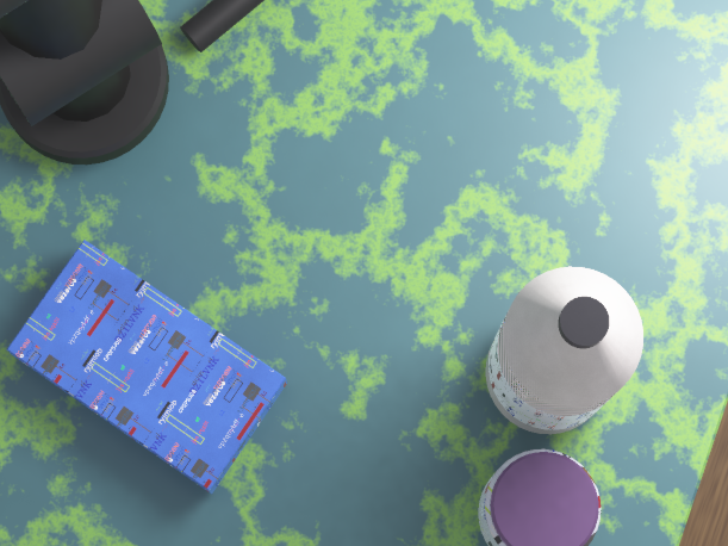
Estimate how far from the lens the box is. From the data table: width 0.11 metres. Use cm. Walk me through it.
Physical span = 11.0 cm (given)
Endpoints: (108, 422), (187, 310)
Apparent span = √((187 − 108)² + (422 − 310)²) = 137 px
Focal length ≈ 2680 px
Distance from the camera = focal length × physical span ÷ apparent span = 2680 × 11.0 ÷ 137 = 215.2 cm
